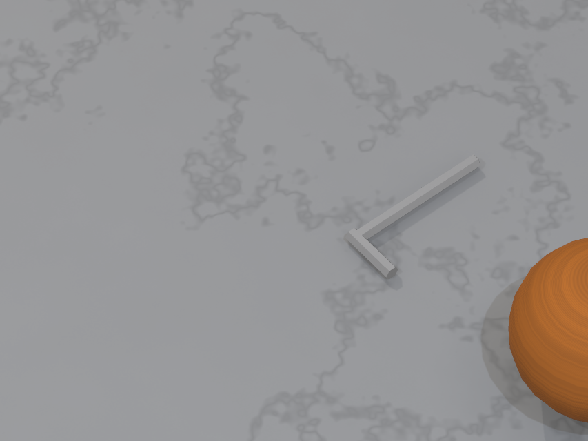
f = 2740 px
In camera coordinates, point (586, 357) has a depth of 108.3 cm.
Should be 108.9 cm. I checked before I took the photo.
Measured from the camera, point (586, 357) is 108.9 cm away.
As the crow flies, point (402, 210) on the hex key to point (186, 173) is 9.9 cm.
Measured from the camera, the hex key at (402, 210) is 120.2 cm away.
